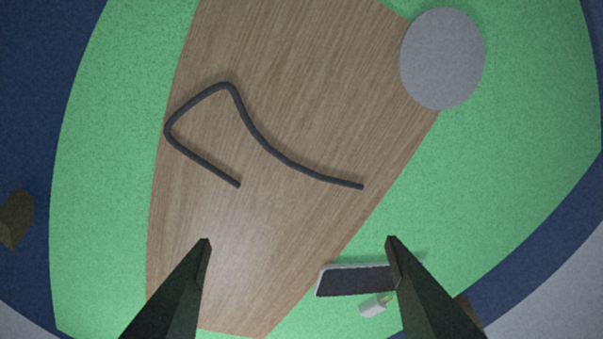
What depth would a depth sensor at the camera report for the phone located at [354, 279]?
33.9 cm, roughly.

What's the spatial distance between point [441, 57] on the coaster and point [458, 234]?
I'd say 26.3 cm.

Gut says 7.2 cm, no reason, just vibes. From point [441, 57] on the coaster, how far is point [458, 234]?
About 26.3 cm.

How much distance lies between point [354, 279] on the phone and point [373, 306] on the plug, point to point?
I'd say 9.4 cm.

